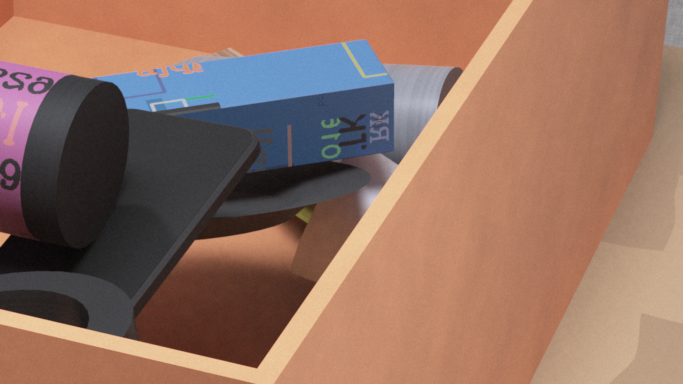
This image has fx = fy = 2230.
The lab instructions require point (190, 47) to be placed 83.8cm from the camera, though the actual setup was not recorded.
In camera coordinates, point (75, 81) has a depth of 85.3cm.
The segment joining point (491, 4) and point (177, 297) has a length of 27.1cm.
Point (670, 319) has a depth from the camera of 108.3cm.
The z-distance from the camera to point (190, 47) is 131.4cm.
